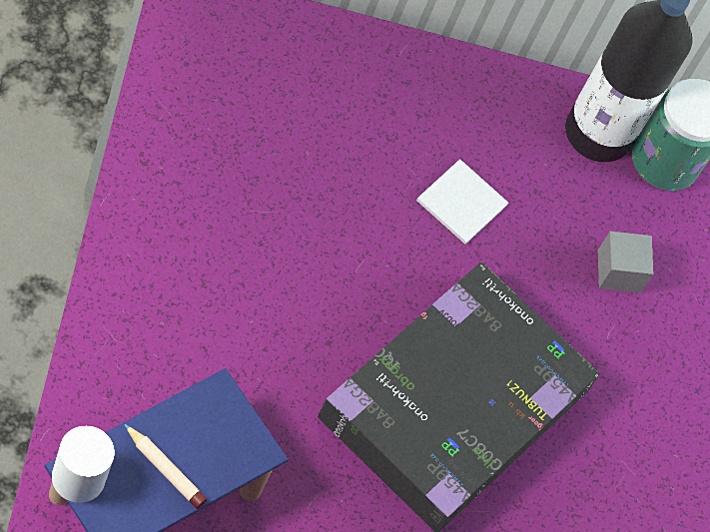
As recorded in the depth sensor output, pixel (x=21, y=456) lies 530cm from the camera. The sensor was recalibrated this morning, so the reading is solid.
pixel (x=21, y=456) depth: 530cm
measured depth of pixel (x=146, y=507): 391cm
